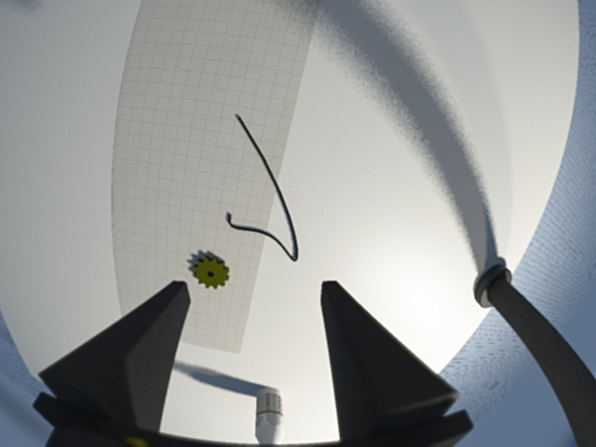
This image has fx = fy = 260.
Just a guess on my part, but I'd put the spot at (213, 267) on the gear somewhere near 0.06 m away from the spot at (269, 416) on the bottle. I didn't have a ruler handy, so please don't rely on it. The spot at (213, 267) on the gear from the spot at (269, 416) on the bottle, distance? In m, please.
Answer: 0.31 m
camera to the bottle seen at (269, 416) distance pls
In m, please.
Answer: That's 0.39 m.
